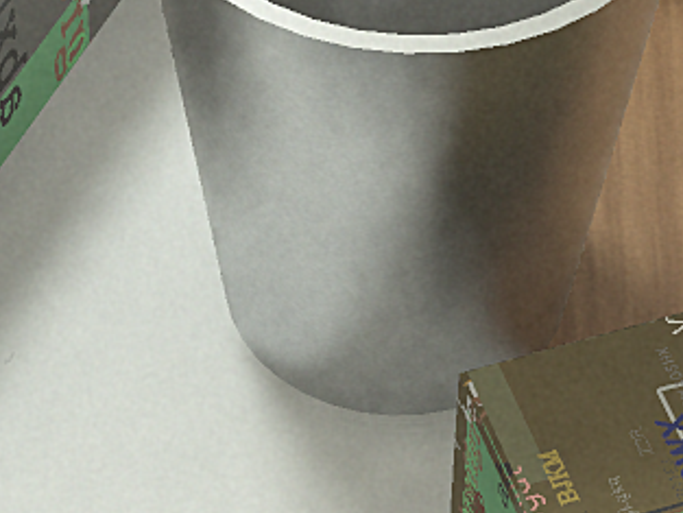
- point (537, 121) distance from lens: 44.1 cm
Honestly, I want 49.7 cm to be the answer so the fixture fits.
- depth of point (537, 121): 44.1 cm
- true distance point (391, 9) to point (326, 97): 7.6 cm
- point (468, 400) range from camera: 45.3 cm
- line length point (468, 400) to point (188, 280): 7.5 cm
